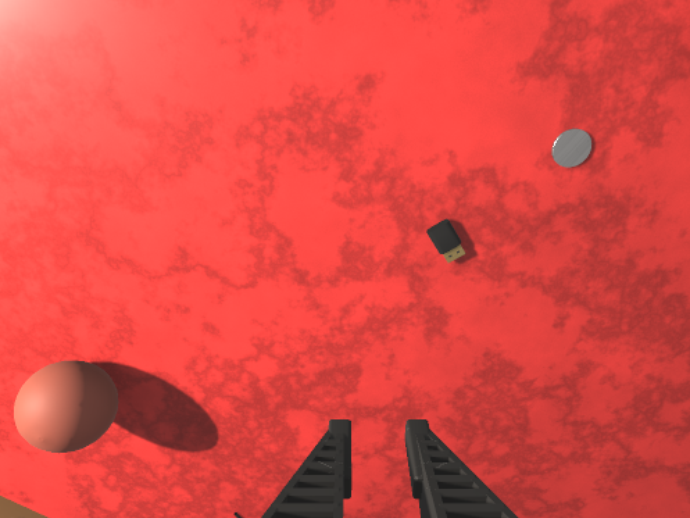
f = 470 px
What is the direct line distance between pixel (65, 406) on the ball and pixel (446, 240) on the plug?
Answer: 305 mm
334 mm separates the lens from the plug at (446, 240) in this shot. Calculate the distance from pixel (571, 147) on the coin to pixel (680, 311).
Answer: 164 mm
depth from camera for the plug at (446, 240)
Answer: 334 mm
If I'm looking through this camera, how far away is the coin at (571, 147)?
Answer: 310 mm
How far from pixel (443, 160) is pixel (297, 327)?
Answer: 170 mm
